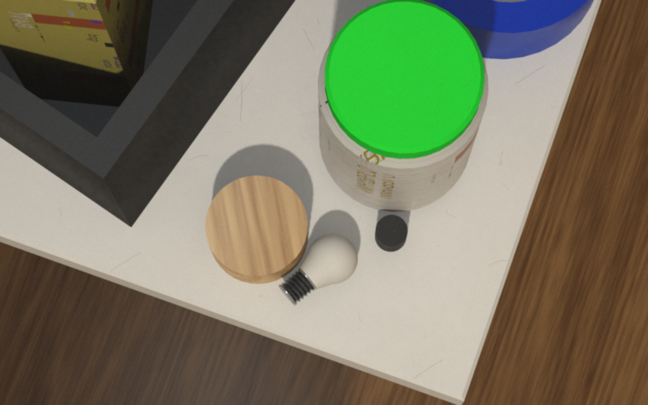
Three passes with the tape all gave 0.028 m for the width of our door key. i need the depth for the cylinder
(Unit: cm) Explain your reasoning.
Actual size ≈ 5.1 cm
Edge pixels: (209, 243), (306, 215)
Size in pixels = √((306 − 209)² + (243 − 215)²) = 101 px
Focal length ≈ 1860 px
Distance from the camera = focal length × actual size ÷ size in pixels = 1860 × 5.1 ÷ 101 = 93.9 cm
